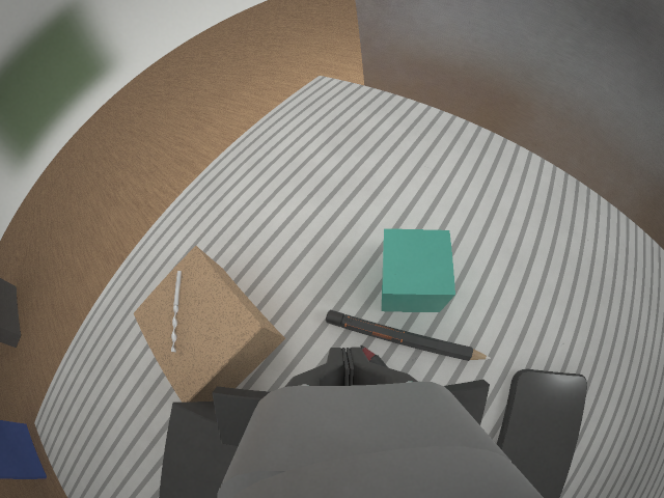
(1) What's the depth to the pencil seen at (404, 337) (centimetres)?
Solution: 17.1 centimetres.
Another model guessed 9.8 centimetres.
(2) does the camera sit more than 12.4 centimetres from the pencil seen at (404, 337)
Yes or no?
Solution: Yes.
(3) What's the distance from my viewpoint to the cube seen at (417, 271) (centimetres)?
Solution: 15.6 centimetres.
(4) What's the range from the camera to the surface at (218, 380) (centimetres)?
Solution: 14.9 centimetres.
